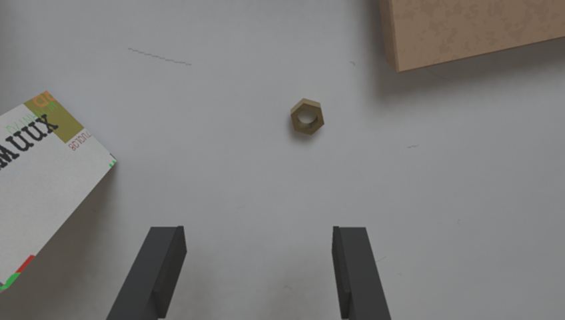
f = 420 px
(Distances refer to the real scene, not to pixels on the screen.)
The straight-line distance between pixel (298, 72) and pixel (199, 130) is 5 cm.
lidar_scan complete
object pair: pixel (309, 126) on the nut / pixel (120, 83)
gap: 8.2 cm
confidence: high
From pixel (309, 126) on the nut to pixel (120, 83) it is 8.2 cm.
